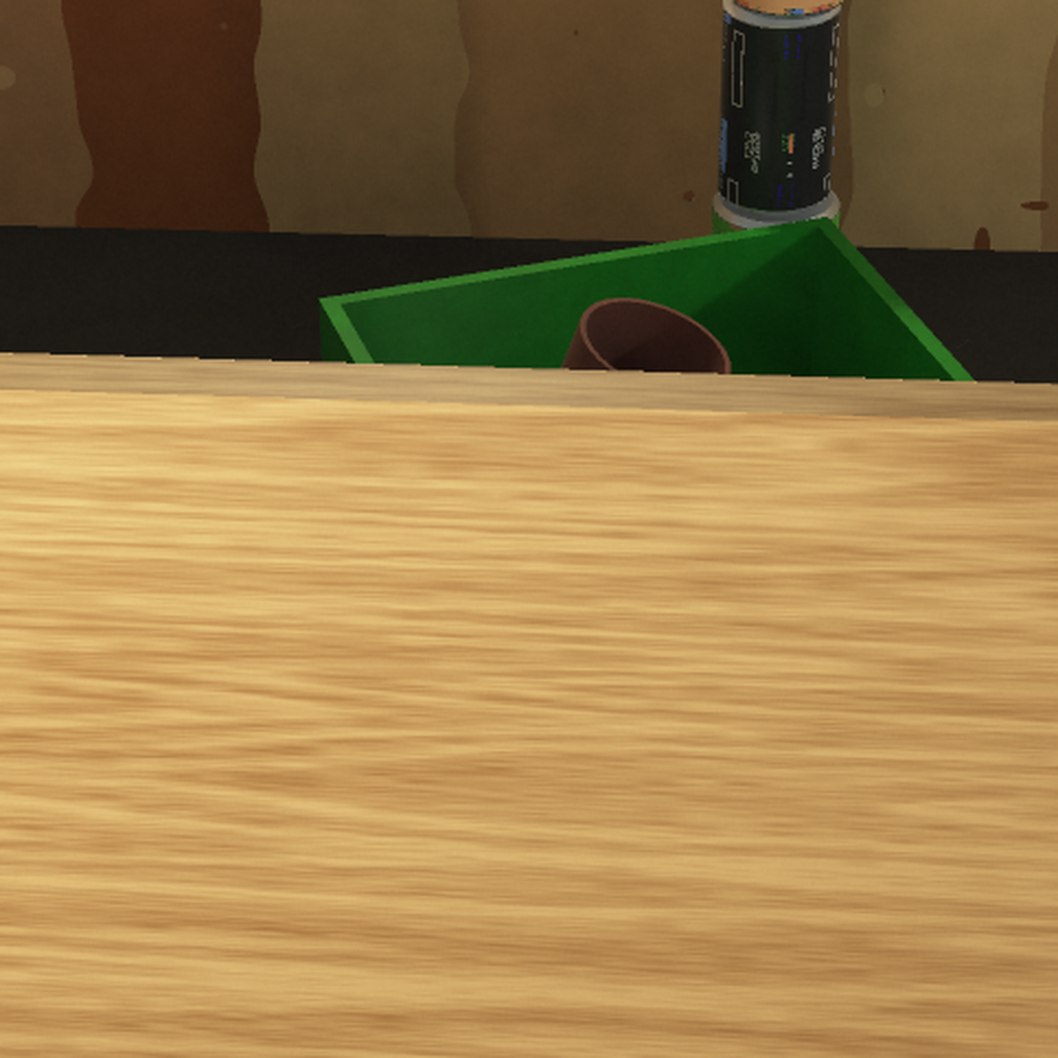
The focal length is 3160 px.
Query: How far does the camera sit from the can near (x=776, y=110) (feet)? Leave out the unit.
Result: 5.8
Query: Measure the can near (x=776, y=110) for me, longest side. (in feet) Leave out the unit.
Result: 0.4
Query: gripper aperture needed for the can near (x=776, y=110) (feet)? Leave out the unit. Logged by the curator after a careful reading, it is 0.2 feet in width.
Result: 0.2
